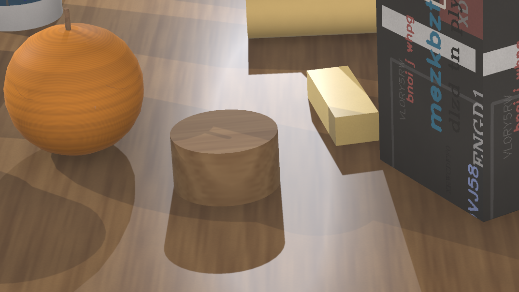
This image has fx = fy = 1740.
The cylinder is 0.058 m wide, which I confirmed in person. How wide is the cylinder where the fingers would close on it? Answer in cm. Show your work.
Actual span = 5.8 cm (from the question)
There's nothing to calculate: the width is 5.8 cm.
